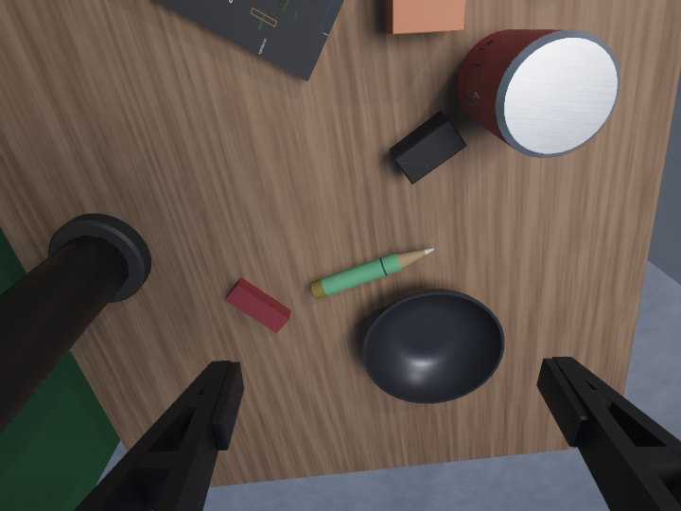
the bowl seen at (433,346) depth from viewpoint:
483 mm
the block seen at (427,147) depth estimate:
350 mm
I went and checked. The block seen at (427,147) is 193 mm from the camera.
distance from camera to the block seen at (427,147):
193 mm
